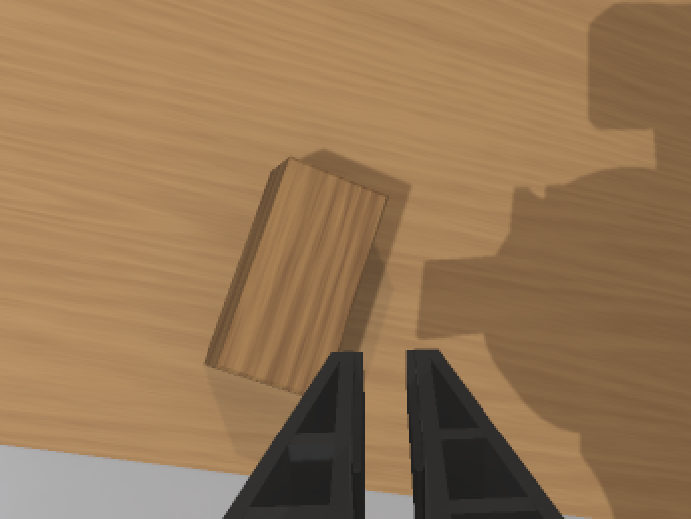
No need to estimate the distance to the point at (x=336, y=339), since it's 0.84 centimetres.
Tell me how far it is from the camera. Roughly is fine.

0.84 centimetres can't be right. It looks like about 28 centimetres.

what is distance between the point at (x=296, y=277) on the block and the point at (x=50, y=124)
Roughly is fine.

10 centimetres

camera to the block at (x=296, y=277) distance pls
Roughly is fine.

28 centimetres

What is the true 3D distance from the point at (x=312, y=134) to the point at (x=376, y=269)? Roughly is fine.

5 centimetres

